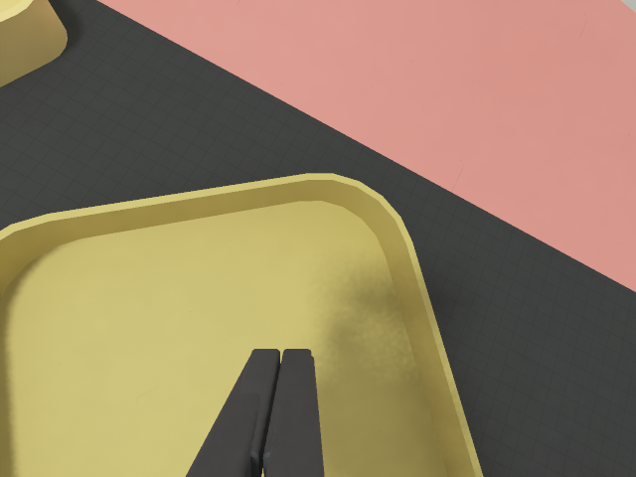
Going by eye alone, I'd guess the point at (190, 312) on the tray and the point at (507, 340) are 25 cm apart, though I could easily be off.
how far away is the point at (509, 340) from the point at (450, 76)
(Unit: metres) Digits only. 0.205
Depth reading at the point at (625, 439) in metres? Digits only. 0.241
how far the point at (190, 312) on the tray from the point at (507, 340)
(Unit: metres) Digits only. 0.205
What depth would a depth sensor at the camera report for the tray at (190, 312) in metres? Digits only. 0.212
